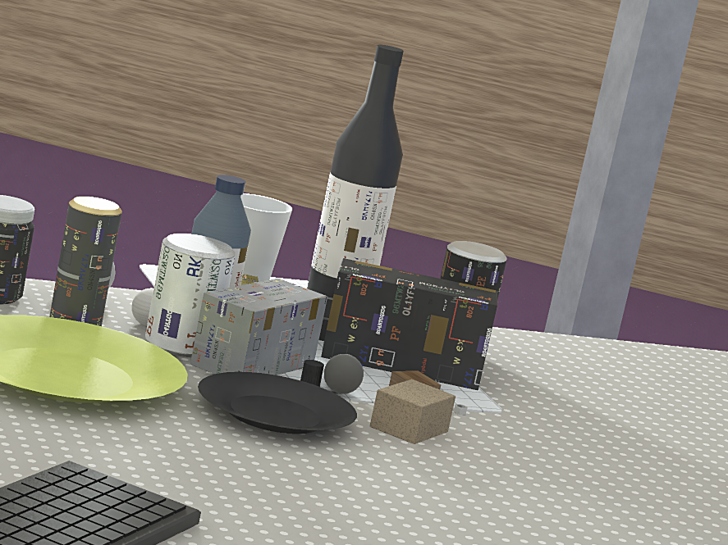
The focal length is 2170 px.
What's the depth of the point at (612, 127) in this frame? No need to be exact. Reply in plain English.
The distance between the lens and the point at (612, 127) is 3.9 m.
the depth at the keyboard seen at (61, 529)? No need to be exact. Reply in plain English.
The depth of the keyboard seen at (61, 529) is 1.7 m.
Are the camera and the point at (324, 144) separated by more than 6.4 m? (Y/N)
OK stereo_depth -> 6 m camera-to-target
N
